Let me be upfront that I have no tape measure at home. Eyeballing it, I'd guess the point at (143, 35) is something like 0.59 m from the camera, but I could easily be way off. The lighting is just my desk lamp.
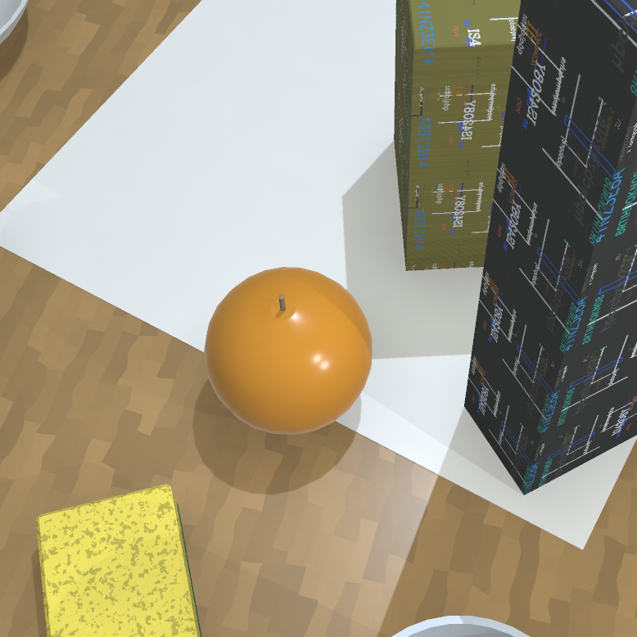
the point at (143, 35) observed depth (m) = 0.694
